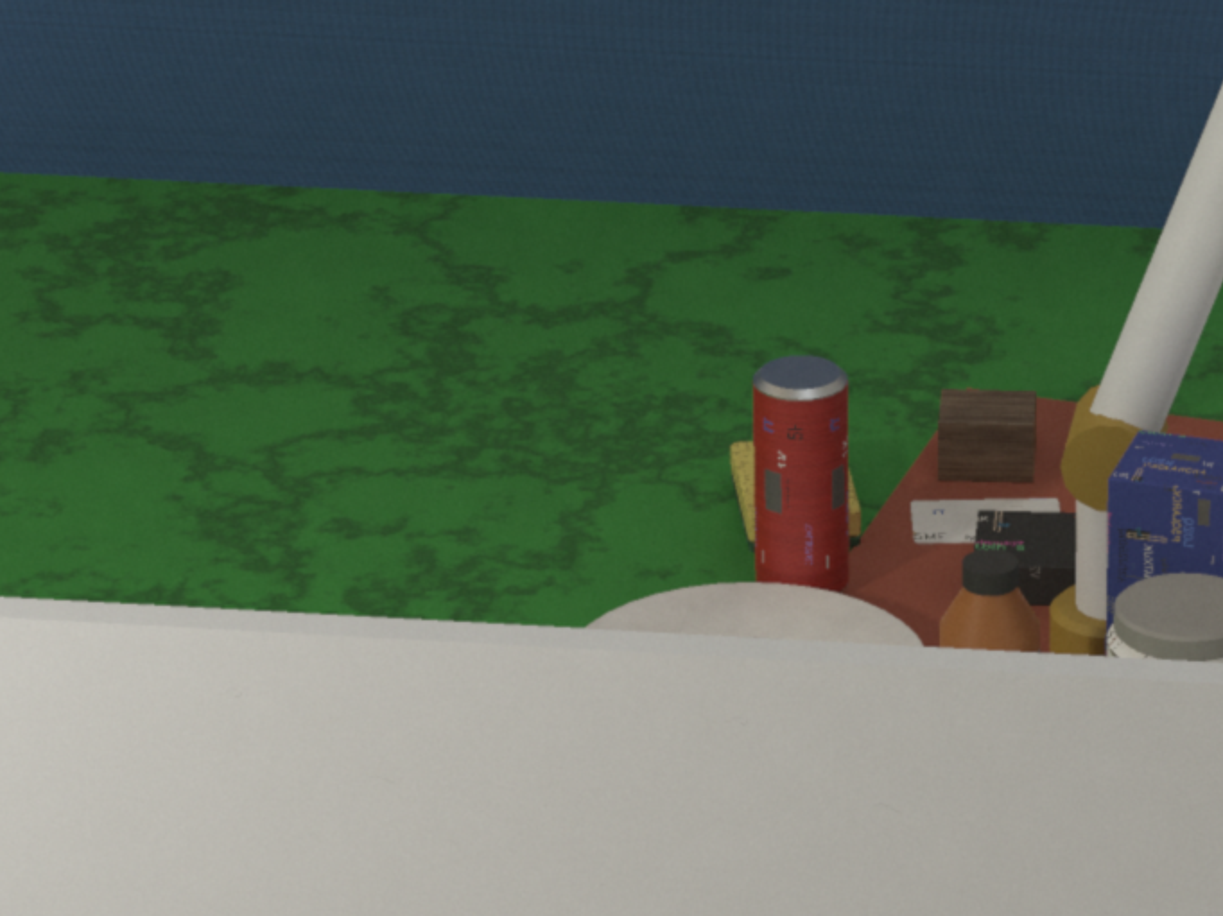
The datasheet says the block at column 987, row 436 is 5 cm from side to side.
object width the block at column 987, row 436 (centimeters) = 5
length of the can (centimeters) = 12
